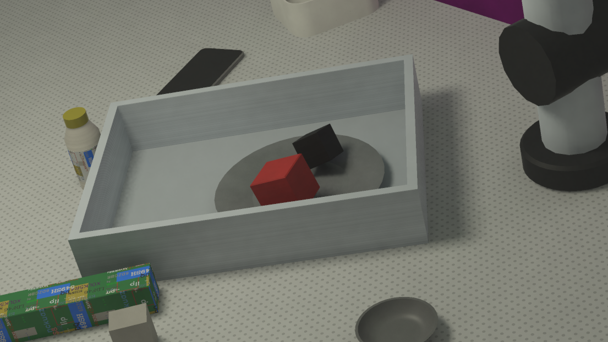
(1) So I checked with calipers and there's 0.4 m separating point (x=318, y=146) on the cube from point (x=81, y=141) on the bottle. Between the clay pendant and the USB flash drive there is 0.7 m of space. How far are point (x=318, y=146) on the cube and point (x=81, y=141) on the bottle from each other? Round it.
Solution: 0.4 m.
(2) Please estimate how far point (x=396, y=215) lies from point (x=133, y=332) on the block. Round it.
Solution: 0.4 m.
